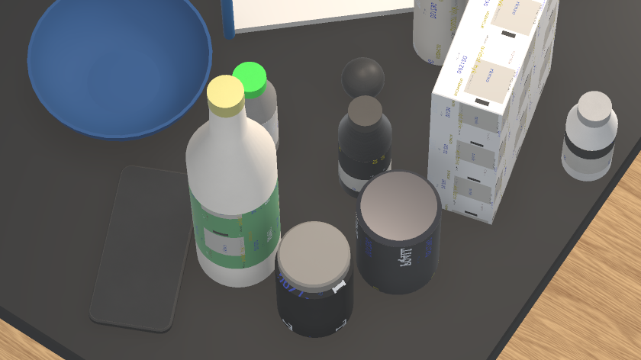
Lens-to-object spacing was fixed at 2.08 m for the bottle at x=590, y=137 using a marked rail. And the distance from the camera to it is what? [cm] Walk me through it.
Distance from the camera = 208.0 cm (given)
Answer: 208.0 cm
